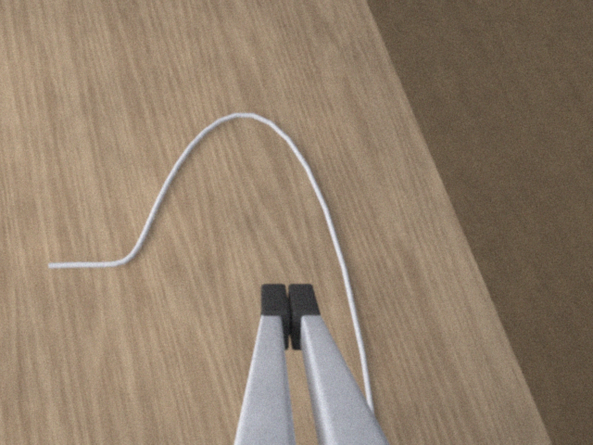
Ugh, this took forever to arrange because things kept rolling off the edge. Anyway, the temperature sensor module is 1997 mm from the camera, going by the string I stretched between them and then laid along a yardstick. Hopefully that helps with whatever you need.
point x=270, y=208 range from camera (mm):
358
